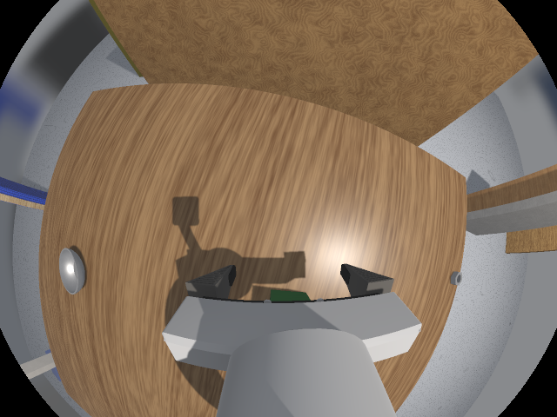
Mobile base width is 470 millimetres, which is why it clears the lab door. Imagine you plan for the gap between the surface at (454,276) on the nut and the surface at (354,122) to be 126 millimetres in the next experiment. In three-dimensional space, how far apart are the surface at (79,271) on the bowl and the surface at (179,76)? 643 millimetres.
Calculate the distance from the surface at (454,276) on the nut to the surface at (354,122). 349 millimetres.
